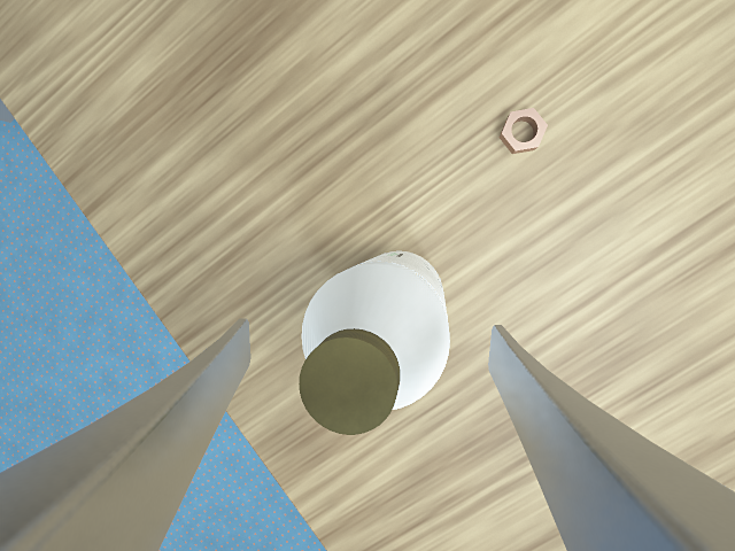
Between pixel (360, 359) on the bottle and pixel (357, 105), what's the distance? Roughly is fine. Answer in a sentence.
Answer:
Between pixel (360, 359) on the bottle and pixel (357, 105), the distance is 25 centimetres.
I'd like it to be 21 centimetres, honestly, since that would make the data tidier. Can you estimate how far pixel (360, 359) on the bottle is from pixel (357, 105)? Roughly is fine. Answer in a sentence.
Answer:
The segment joining pixel (360, 359) on the bottle and pixel (357, 105) has a length of 25 centimetres.
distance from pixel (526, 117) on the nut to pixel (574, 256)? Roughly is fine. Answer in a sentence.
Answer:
The straight-line distance between pixel (526, 117) on the nut and pixel (574, 256) is 10 centimetres.
